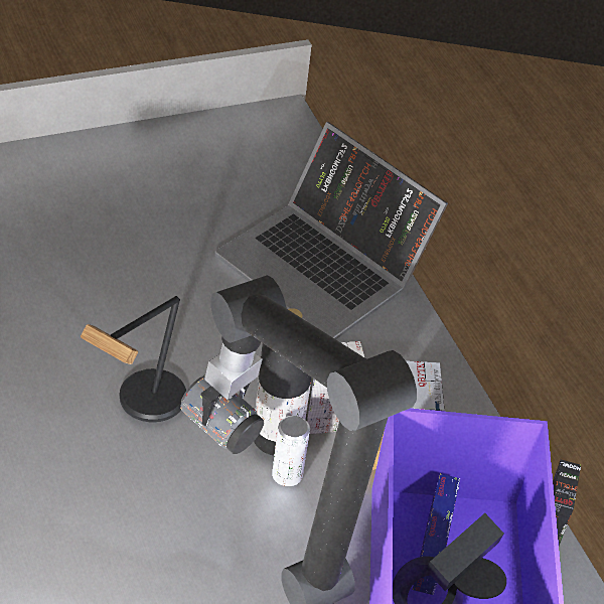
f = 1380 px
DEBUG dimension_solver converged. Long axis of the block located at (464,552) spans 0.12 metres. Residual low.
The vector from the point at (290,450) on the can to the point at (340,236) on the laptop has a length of 0.62 metres.
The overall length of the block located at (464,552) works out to 0.12 metres.
